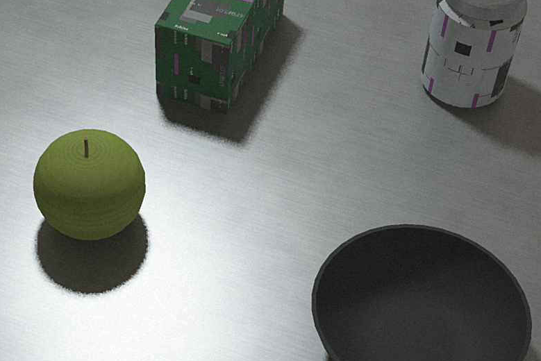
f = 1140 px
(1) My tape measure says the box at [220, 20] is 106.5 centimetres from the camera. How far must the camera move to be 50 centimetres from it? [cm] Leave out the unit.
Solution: 56.5
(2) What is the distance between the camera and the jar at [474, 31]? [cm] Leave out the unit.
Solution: 105.6
